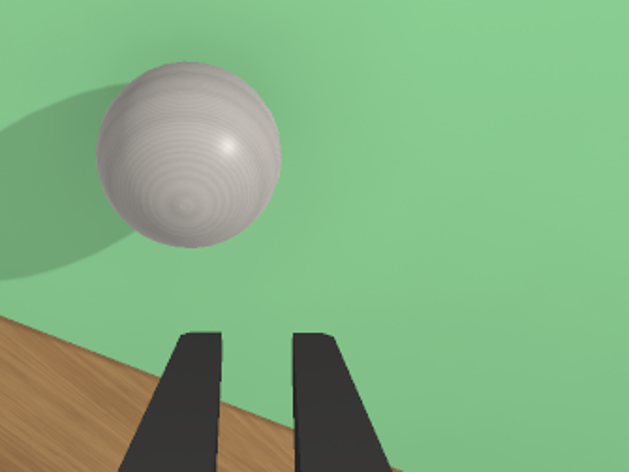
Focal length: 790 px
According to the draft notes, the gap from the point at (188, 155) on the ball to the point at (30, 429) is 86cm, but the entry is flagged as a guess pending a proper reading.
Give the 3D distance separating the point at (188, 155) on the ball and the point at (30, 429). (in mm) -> About 141 mm.
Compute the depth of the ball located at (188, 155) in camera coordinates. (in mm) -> About 149 mm.
